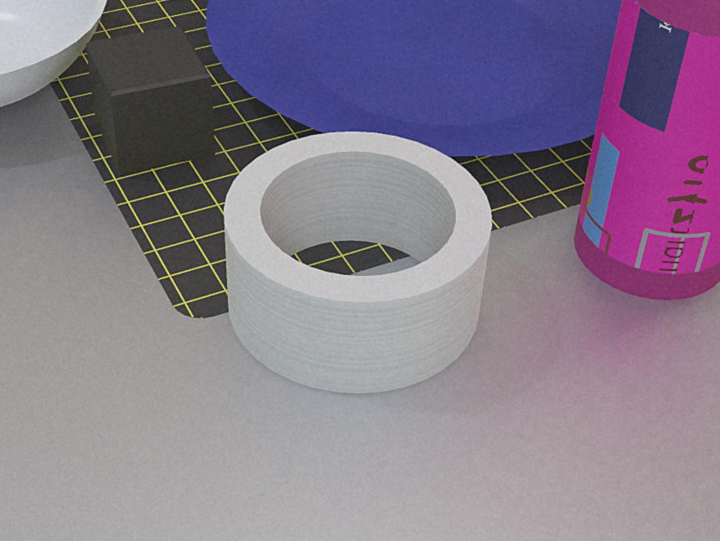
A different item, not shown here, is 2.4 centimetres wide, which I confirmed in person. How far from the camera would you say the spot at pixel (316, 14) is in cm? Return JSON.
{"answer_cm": 66.7}
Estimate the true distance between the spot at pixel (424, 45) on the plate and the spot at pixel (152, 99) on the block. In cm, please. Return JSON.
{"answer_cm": 17.1}
